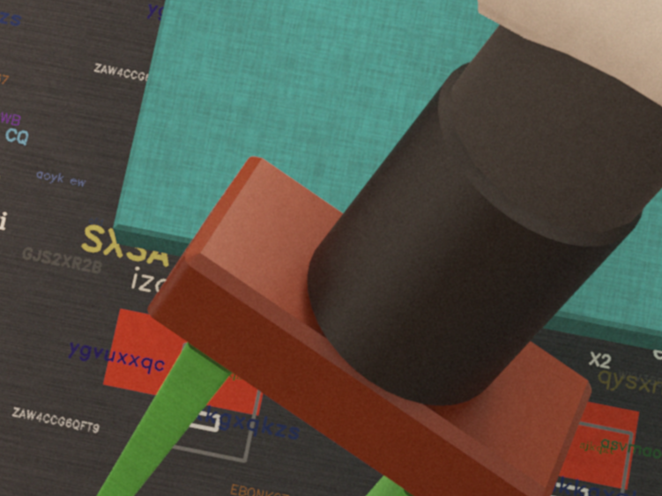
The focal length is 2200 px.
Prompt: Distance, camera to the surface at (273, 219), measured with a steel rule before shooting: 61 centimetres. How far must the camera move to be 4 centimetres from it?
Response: 57 centimetres

